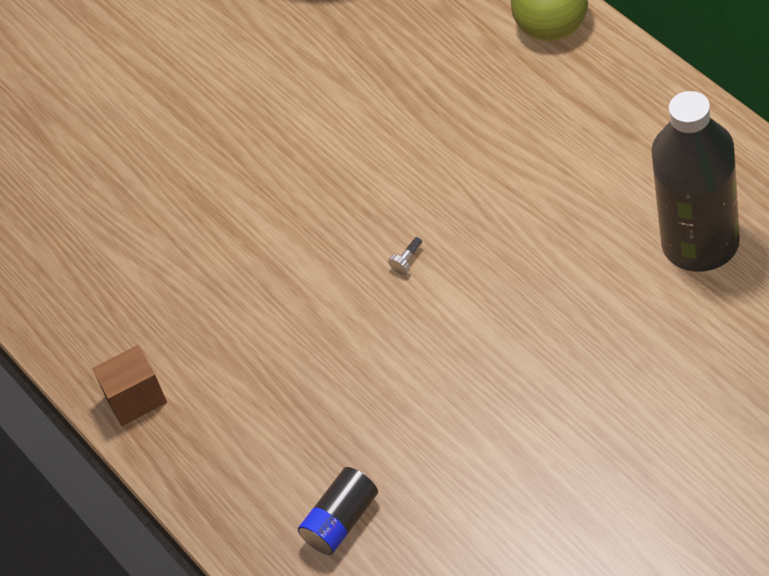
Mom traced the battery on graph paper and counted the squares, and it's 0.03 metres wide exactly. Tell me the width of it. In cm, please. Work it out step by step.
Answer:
Physical size = 3.0 cm (from the question)
So the width is 3.0 cm.
